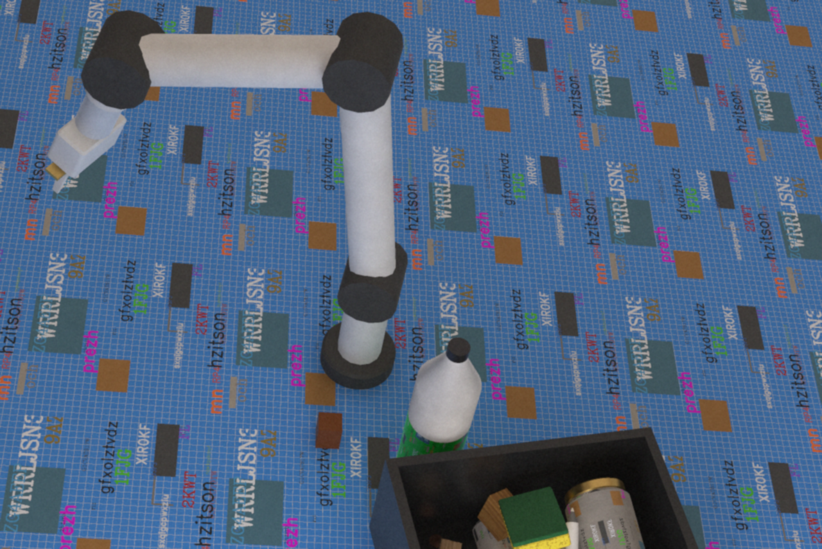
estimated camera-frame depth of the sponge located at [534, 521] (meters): 2.11
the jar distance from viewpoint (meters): 2.13
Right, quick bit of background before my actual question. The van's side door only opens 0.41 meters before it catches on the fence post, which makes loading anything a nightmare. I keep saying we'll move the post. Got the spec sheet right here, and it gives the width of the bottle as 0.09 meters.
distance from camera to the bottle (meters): 2.22
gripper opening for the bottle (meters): 0.09
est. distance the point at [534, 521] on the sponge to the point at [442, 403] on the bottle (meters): 0.2
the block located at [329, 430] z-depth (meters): 2.41
